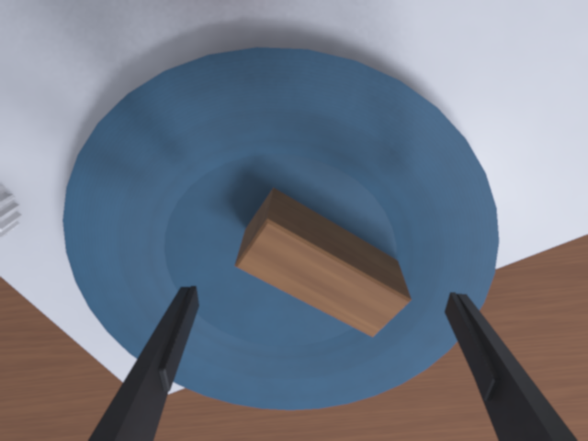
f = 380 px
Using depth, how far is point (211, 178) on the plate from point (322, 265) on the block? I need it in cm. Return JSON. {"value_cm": 7.6}
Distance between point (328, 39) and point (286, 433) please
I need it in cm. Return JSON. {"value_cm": 30.3}
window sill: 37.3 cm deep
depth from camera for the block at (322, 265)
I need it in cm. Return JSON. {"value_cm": 18.3}
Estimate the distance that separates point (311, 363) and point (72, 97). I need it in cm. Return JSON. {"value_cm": 21.6}
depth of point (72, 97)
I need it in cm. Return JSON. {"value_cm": 18.9}
